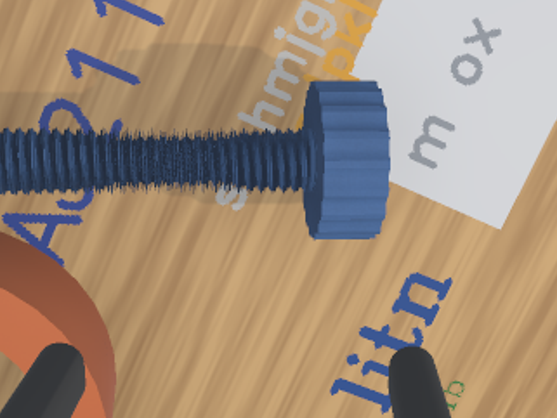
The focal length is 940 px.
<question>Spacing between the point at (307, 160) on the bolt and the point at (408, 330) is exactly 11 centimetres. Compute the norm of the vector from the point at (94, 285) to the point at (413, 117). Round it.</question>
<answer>The Euclidean distance from the point at (94, 285) to the point at (413, 117) measures 16 centimetres.</answer>
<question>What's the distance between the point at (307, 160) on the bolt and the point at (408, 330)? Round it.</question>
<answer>From the point at (307, 160) on the bolt to the point at (408, 330) it is 11 centimetres.</answer>
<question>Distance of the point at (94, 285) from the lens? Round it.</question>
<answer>The camera is separated from the point at (94, 285) by 41 centimetres.</answer>
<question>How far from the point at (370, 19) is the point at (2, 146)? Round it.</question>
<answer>As the crow flies, the point at (2, 146) to the point at (370, 19) is 16 centimetres.</answer>
